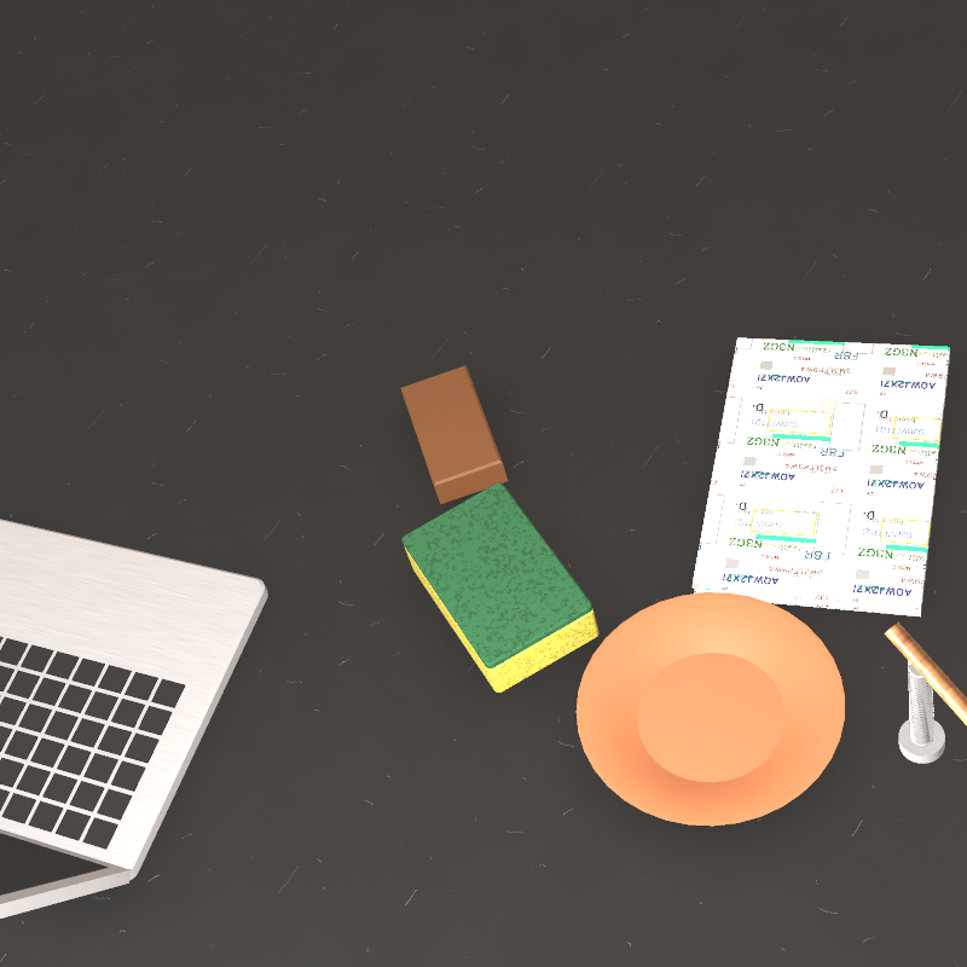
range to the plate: 1081 mm
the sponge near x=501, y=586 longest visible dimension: 112 mm
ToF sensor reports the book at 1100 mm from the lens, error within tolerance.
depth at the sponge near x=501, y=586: 1086 mm
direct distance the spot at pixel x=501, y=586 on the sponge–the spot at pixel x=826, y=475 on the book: 195 mm
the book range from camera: 1100 mm
